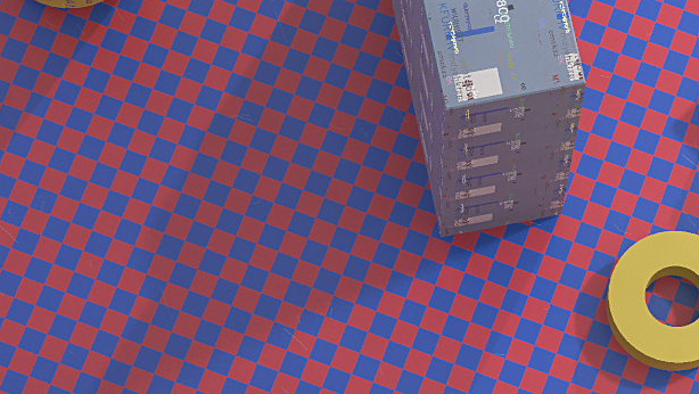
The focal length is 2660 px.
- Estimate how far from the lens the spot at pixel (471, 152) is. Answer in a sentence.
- It's about 48.9 in away.
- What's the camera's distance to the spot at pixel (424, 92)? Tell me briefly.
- 50.9 in, roughly.
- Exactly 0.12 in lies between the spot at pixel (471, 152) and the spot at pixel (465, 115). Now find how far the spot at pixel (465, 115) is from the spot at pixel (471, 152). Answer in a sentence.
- Roughly 2.3 in. The 0.12 in figure must have the wrong number or unit.
